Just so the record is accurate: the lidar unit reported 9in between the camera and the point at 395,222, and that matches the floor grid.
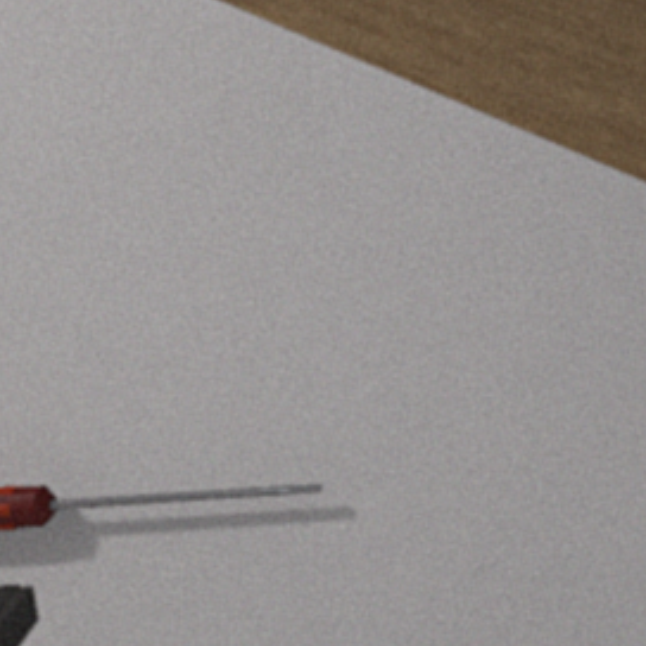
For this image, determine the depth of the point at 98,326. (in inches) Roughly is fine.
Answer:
Along the camera's viewing axis, the point at 98,326 is 8in out.
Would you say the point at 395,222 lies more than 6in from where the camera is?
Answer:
yes
